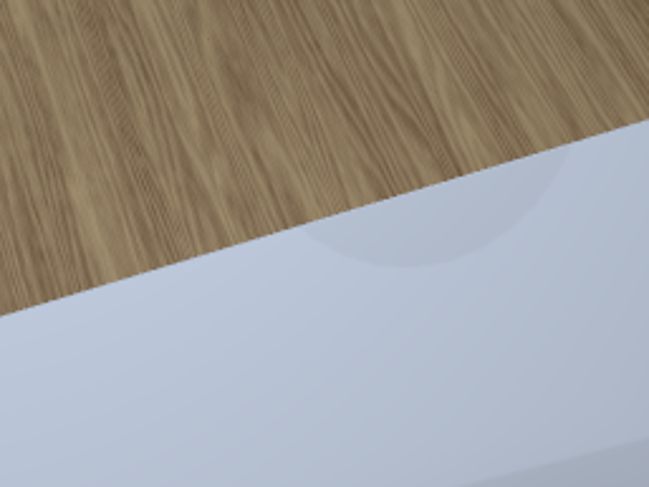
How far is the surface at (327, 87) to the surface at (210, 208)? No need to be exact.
As the crow flies, the surface at (327, 87) to the surface at (210, 208) is 20 cm.

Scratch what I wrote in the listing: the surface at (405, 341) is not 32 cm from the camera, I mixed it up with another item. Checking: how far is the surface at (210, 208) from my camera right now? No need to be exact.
The surface at (210, 208) is at a depth of 114 cm.

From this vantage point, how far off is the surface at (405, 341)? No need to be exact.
The surface at (405, 341) sits 31 cm from the camera.

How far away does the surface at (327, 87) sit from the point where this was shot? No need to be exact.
Relative to the camera, the surface at (327, 87) sits at a depth of 122 cm.

